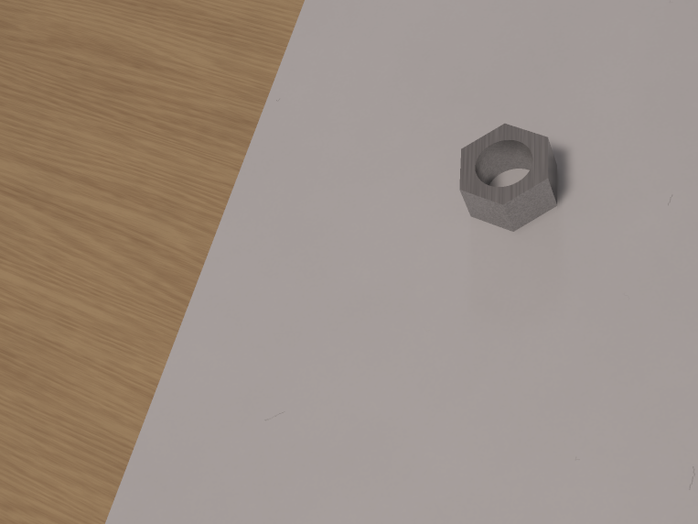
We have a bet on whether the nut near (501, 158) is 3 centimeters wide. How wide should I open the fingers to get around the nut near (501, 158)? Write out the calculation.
Depth: about 31.6 cm
Opposite edges: (465, 203), (552, 152)
Size in the image = sqrt((552 - 465)^2 + (203 - 152)^2) = 101 px
Focal length: about 1480 px
Actual size = depth * size in the image / focal length = 31.6 * 101 / 1480 = 2.2 cm
